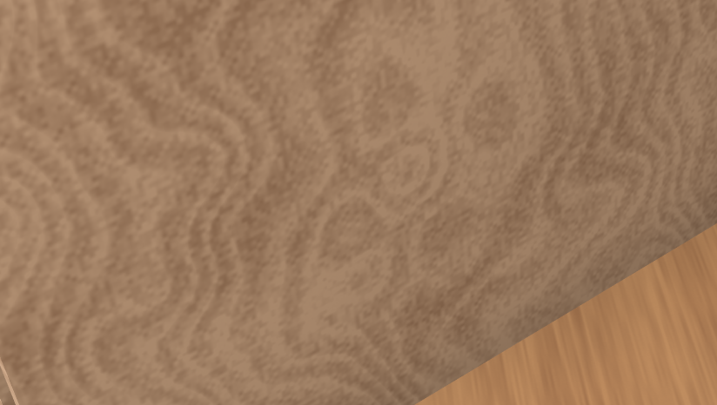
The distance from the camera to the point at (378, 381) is 0.47 m.
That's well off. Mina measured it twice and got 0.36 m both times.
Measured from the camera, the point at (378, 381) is 0.36 m away.
